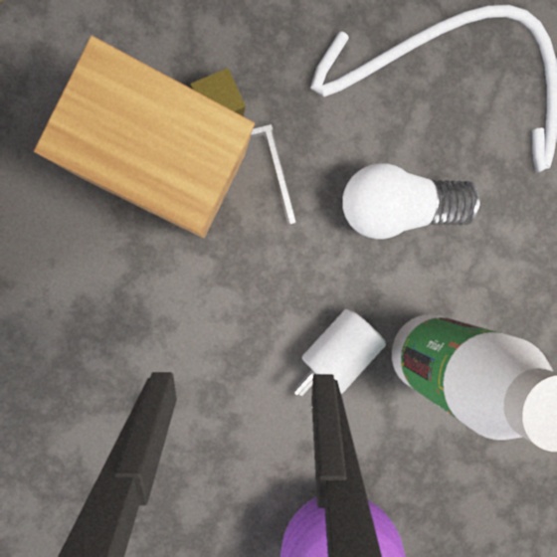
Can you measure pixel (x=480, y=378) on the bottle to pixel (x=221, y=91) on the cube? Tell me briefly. approx 7.6 in
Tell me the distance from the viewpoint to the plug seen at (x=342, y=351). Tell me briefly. 10.7 in from the camera.
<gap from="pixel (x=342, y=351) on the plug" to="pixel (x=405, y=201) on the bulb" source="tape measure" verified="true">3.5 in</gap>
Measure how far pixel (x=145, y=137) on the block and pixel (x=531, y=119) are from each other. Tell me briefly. 9.7 in
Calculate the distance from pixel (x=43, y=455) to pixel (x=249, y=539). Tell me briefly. It comes to 5.3 in.
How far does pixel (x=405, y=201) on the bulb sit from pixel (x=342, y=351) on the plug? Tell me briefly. 3.5 in
